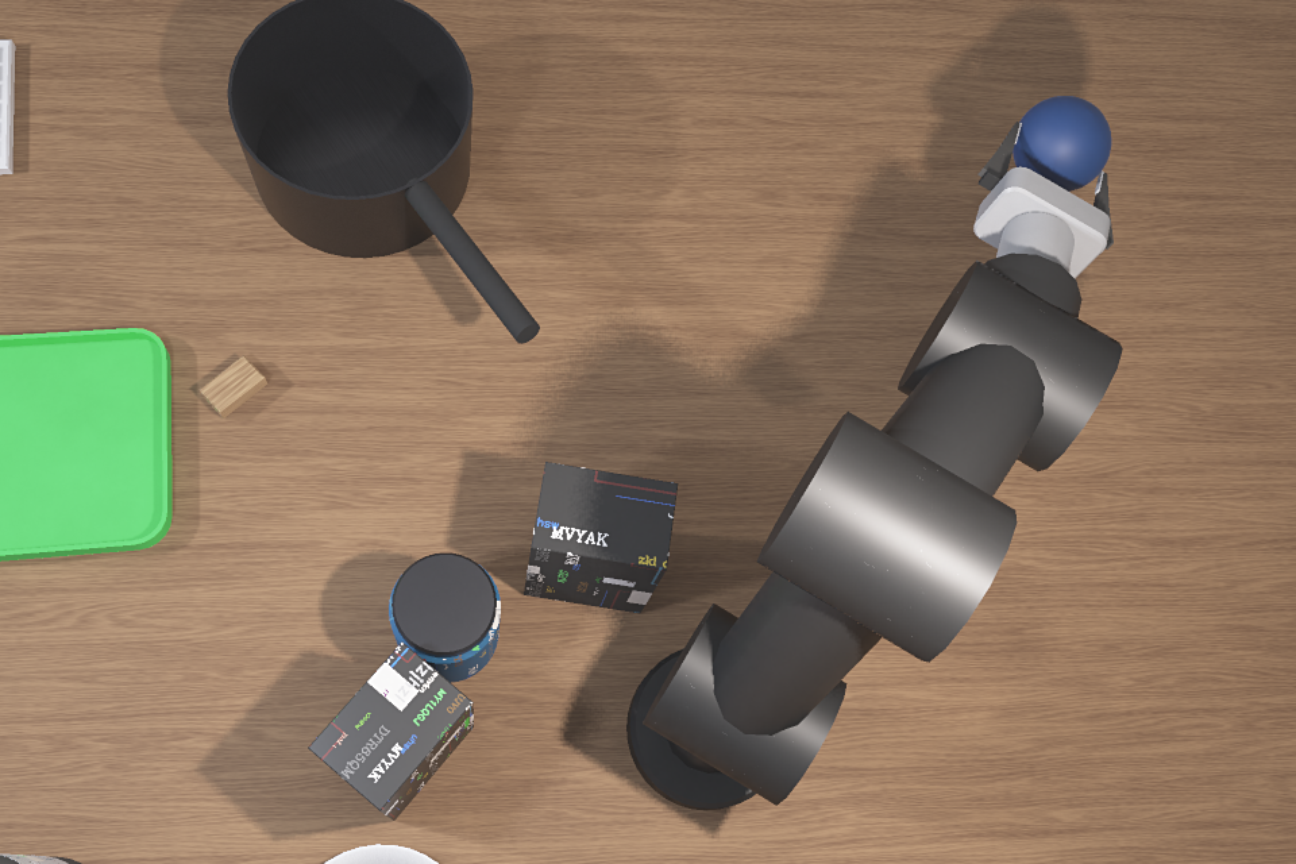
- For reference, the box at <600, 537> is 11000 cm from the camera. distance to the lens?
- I think there's been a mix-up: it looks like 97 cm, not 11000 cm.
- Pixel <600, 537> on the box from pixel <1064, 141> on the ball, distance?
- 45 cm
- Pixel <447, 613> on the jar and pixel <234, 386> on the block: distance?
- 30.1 cm
